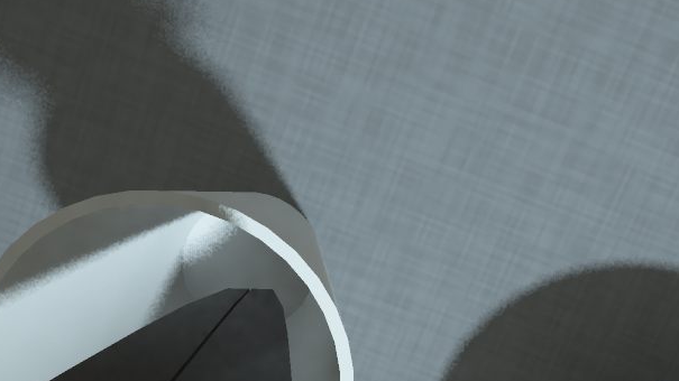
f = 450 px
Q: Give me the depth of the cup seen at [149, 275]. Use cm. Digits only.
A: 16.6
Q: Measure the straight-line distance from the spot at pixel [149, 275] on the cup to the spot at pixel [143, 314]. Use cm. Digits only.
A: 1.4
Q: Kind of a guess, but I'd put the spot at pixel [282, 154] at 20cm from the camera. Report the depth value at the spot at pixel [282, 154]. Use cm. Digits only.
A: 18.6
